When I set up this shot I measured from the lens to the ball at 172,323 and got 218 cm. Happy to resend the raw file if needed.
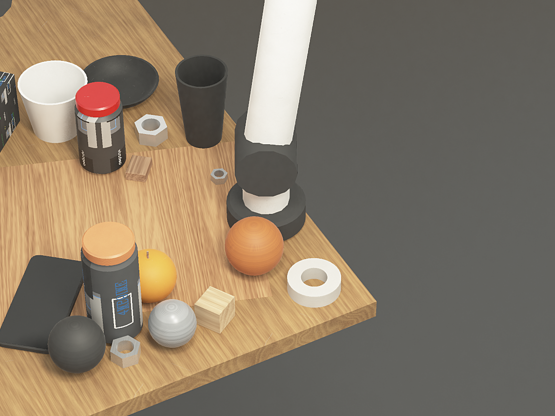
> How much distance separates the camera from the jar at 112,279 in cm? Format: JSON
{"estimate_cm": 214}
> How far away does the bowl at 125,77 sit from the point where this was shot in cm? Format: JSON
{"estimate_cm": 257}
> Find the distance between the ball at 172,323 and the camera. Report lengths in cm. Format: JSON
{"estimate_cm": 218}
